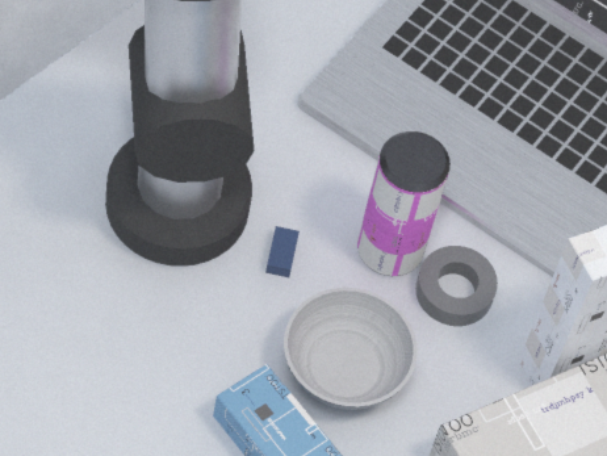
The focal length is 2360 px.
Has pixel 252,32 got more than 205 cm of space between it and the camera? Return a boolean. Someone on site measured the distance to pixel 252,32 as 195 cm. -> false
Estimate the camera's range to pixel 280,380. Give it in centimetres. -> 175 cm
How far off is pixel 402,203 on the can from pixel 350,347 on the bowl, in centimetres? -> 13 cm
